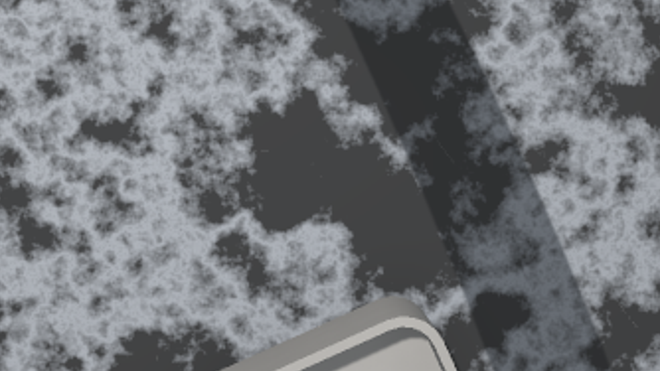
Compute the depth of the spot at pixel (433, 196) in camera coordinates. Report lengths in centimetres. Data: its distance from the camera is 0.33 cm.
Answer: I think there's been a mix-up: it looks like 40.7 cm, not 0.33 cm.
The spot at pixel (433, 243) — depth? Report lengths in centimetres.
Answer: 40.8 cm
